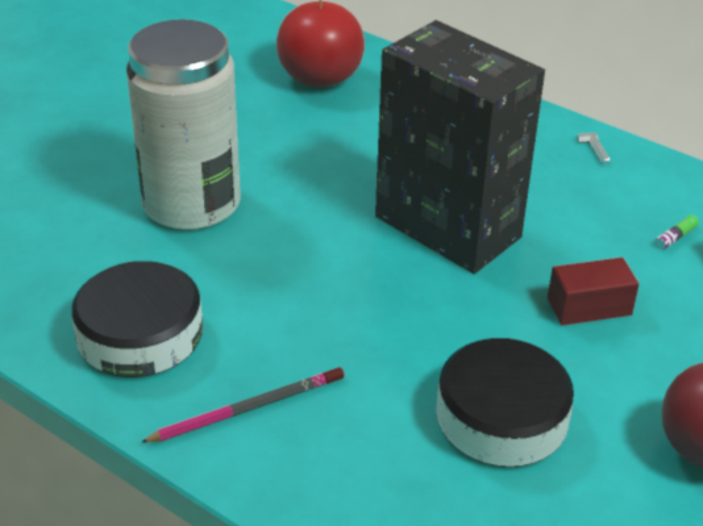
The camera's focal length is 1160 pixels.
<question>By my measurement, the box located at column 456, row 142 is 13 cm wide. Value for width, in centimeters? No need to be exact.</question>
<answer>According to the information above, 13 cm.</answer>
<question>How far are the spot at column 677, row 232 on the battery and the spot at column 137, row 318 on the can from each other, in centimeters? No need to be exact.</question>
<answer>Straight line: 47 cm.</answer>
